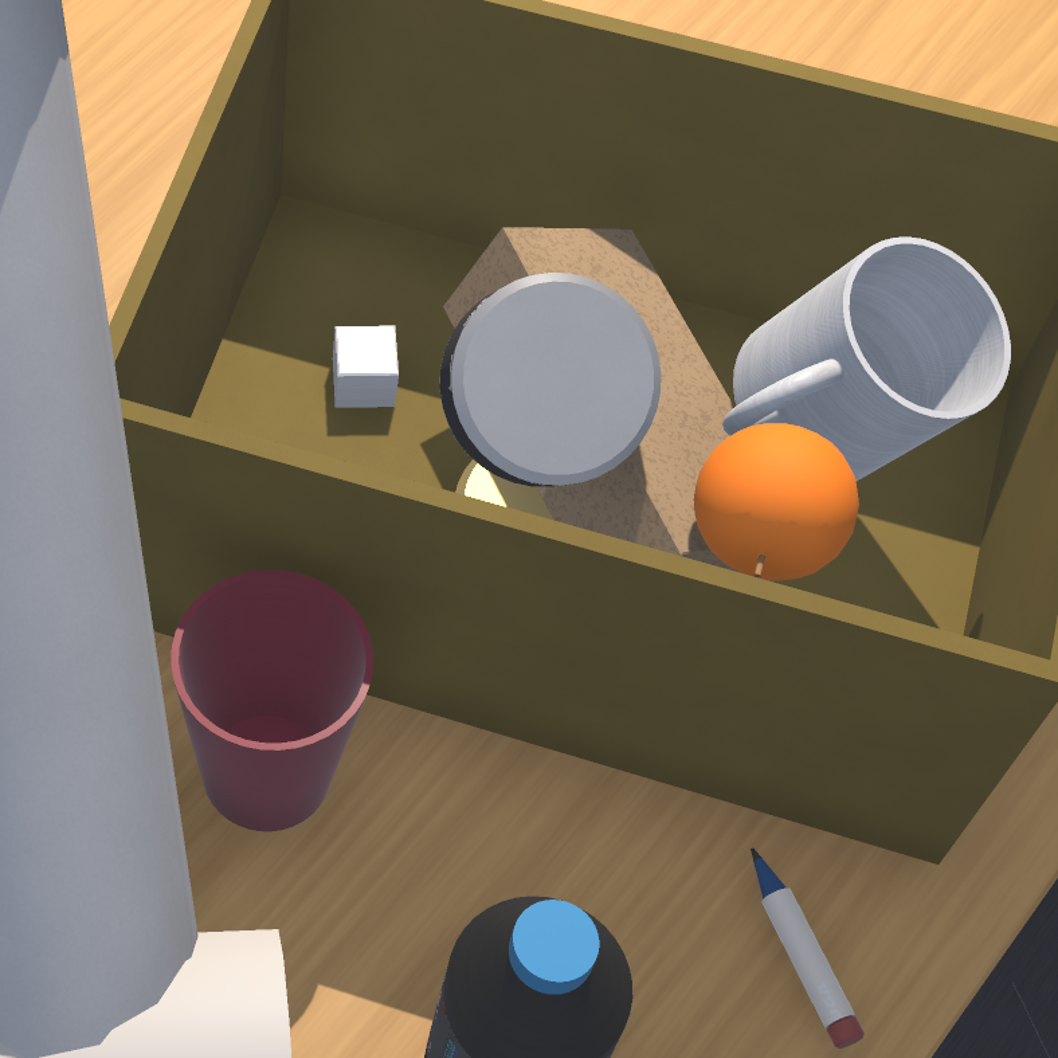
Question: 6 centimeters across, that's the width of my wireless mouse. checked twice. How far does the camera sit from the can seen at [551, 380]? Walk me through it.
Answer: Physical size ~ 8.7 cm
Endpoints: (441, 379), (659, 379)
Apparent size = 659 - 441 = 218 px
Focal length ~ 2280 px
Depth = focal length * physical size / apparent size = 2280 * 8.7 / 218 = 91.0 cm
